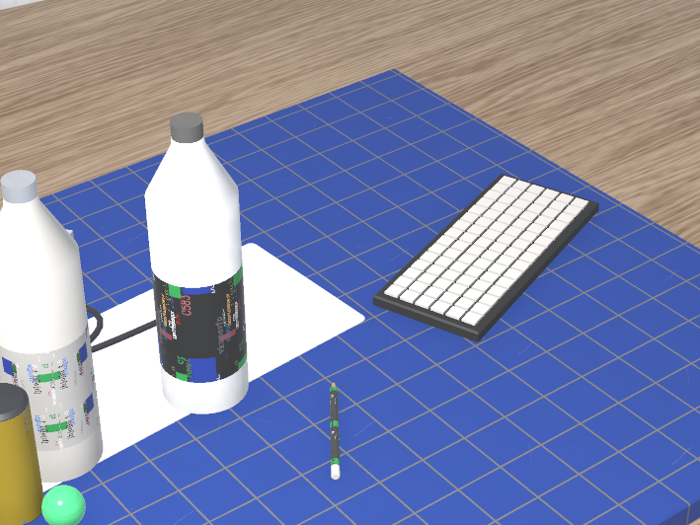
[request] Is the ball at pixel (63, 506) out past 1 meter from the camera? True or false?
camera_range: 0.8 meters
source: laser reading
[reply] False
